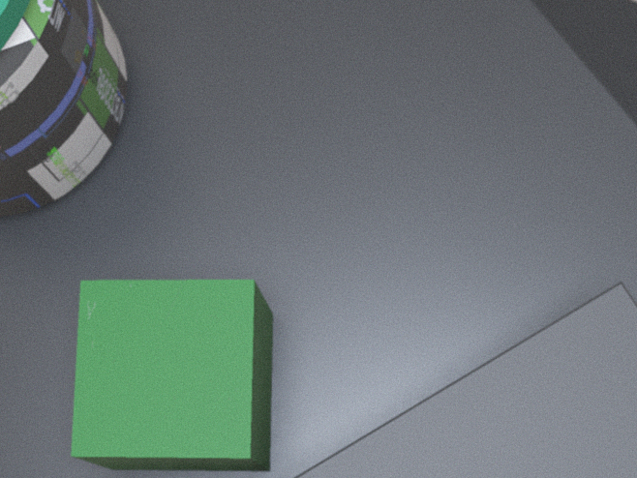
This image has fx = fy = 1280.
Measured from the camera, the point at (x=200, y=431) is 35 cm away.
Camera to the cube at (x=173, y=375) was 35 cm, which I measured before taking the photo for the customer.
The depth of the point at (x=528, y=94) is 41 cm.
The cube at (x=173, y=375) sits 35 cm from the camera.
